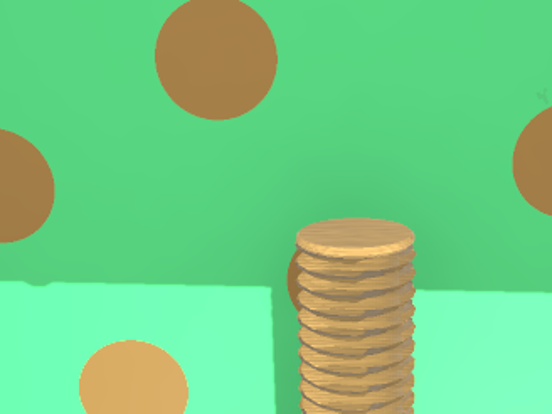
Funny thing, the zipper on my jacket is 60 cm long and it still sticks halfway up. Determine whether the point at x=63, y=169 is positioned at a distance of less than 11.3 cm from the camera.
Yes
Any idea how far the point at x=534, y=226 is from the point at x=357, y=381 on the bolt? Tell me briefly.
Around 2.7 cm.
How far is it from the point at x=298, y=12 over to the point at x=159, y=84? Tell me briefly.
Roughly 1.6 cm.
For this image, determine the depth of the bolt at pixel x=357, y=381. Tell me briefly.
Approximately 7.6 cm.
